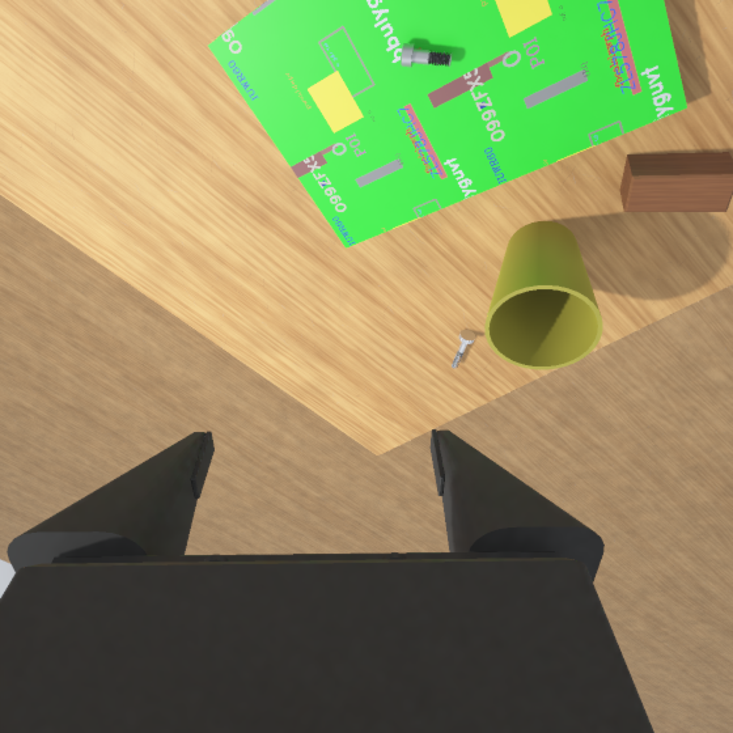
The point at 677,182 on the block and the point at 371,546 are 2395 millimetres apart.
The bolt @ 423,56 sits 334 millimetres from the camera.
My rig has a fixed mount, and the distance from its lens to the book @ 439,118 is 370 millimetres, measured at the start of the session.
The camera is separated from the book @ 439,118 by 370 millimetres.
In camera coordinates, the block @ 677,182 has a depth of 352 millimetres.
